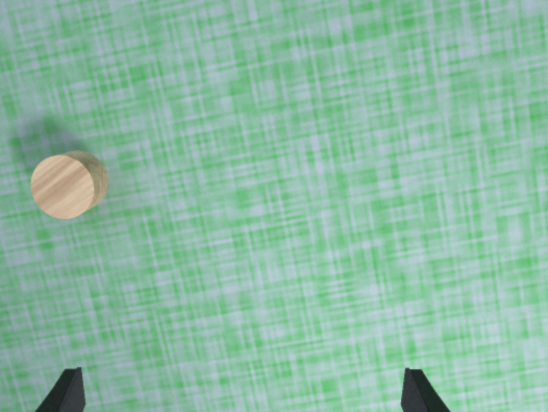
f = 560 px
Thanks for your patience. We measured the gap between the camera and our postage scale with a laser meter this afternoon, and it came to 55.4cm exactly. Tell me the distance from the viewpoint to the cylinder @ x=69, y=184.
30.5cm.
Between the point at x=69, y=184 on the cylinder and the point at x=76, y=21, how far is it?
9.4cm.
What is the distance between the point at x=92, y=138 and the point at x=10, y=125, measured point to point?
4.9cm.
